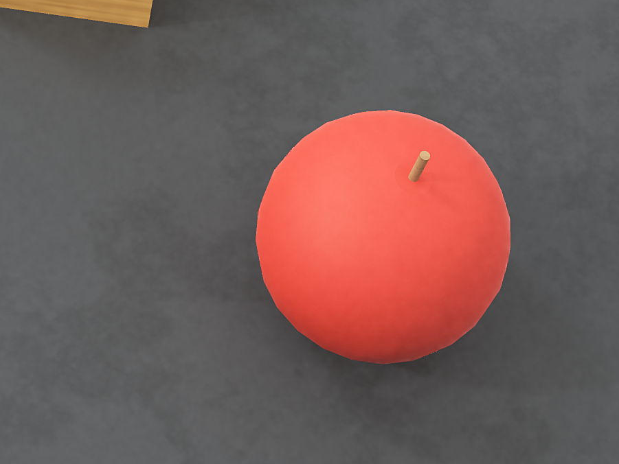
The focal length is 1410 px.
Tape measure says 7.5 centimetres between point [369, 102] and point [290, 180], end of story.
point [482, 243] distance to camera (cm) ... 31.3
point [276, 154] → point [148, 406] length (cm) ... 7.9
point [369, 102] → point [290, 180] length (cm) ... 7.5
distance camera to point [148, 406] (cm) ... 33.1
